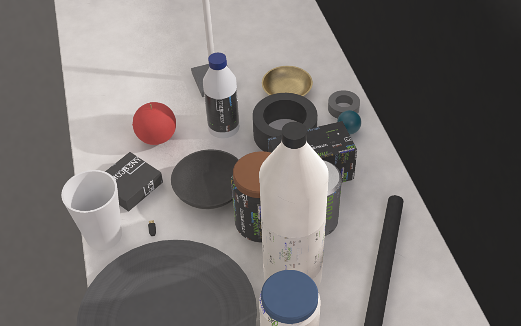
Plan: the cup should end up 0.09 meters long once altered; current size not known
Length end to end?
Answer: 0.13 meters.
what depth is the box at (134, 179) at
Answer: 1.17 meters.
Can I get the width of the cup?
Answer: 0.07 meters.
